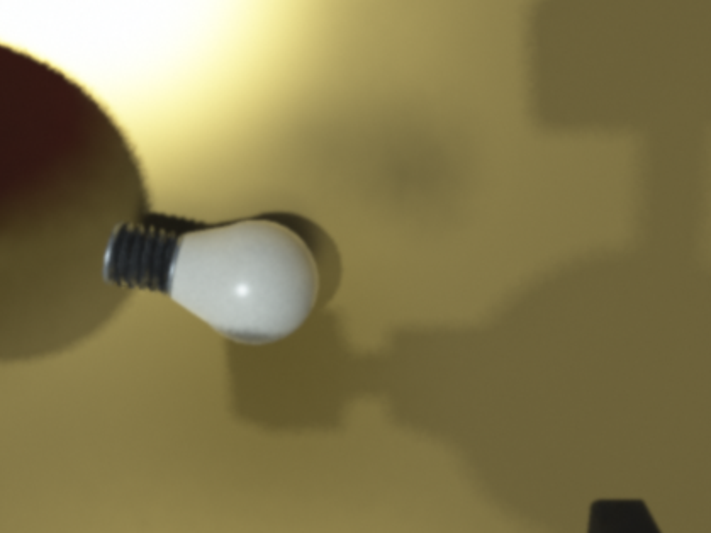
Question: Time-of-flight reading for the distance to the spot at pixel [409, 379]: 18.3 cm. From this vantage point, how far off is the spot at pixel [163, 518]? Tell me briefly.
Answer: The camera is 19.5 cm from the spot at pixel [163, 518].

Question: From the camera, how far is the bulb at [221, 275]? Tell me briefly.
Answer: Depth: 14.7 cm.

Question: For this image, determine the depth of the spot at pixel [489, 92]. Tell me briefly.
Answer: Depth: 16 cm.

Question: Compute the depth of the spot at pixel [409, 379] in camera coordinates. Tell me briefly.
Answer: The stated value is 18.3 cm.

